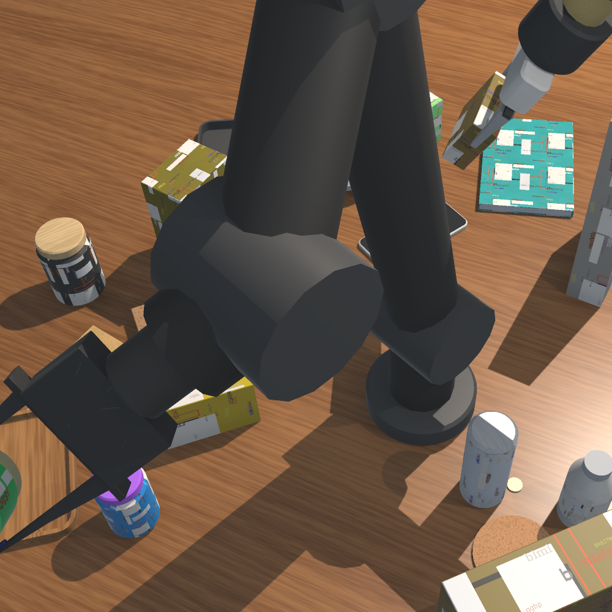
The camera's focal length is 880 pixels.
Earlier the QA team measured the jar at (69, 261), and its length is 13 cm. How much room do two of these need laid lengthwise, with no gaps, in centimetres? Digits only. 26
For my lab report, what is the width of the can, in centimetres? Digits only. 5.2
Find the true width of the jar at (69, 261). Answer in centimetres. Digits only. 7.4
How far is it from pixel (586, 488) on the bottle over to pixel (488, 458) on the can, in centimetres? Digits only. 11.3
